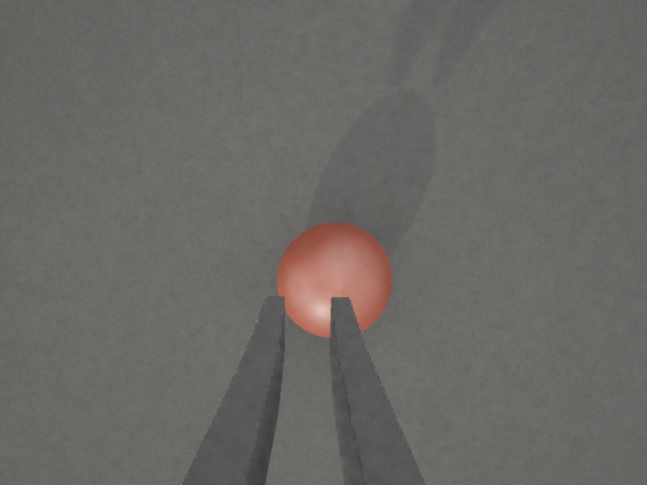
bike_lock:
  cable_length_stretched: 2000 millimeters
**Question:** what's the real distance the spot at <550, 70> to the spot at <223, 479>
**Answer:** 186 millimeters

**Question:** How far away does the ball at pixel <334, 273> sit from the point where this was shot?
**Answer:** 134 millimeters

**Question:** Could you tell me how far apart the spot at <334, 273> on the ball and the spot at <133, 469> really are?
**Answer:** 116 millimeters

